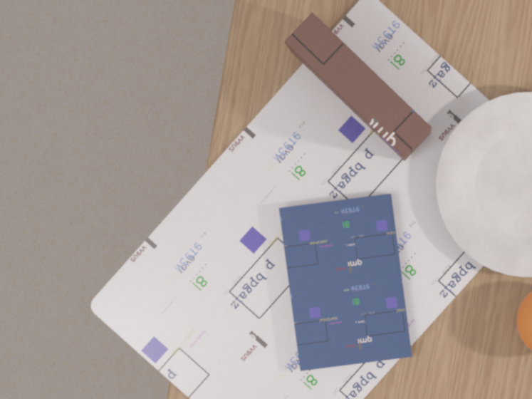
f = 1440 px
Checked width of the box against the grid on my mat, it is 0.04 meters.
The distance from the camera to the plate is 1.43 meters.
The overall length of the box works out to 0.16 meters.
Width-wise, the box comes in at 0.04 meters.
